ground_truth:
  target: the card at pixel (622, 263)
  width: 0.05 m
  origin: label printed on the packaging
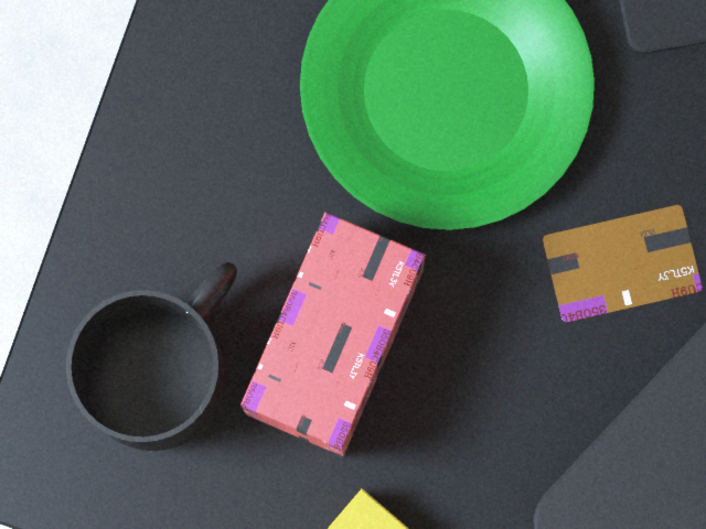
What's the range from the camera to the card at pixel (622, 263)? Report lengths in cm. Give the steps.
Real size ≈ 5.0 cm (your figure)
Edge pixels: (612, 219), (632, 306)
Size in pixels = √((632 − 612)² + (306 − 219)²) = 89 px
Focal length ≈ 2540 px
Depth = focal length × real size / size in pixels = 2540 × 5.0 / 89 = 142.7 cm
